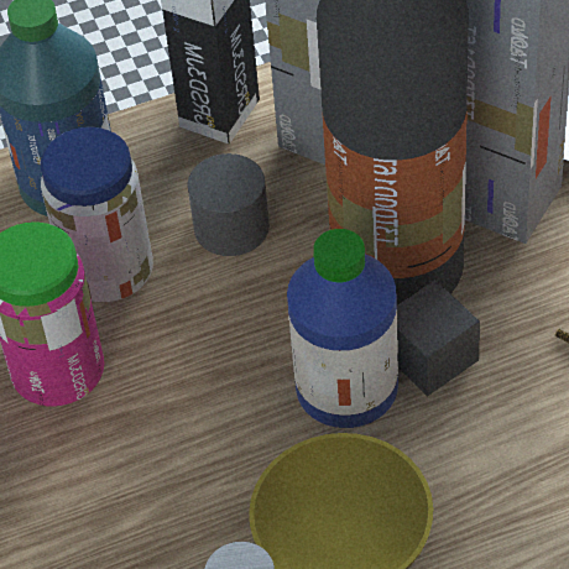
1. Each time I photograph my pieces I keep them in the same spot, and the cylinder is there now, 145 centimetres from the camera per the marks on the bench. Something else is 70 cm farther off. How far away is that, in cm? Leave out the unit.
215
